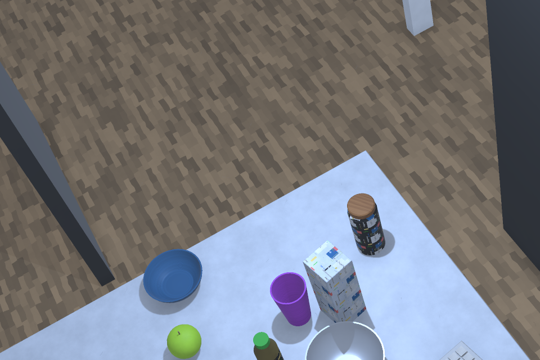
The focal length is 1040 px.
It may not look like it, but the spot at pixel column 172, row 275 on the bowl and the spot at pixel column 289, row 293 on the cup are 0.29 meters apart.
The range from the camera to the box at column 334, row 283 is 1.97 meters.
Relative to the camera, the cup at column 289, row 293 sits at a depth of 2.12 meters.
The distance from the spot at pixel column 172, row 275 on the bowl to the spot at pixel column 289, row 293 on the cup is 0.29 meters.
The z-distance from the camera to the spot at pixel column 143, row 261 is 3.11 meters.
